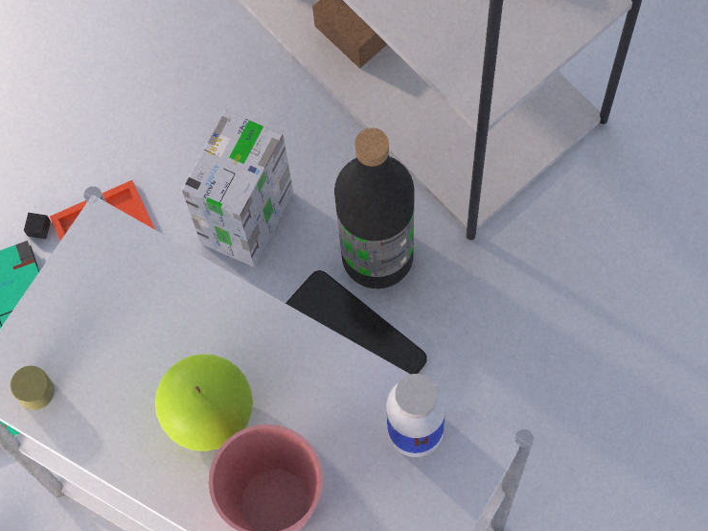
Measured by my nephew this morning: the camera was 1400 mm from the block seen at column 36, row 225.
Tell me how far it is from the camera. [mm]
1400

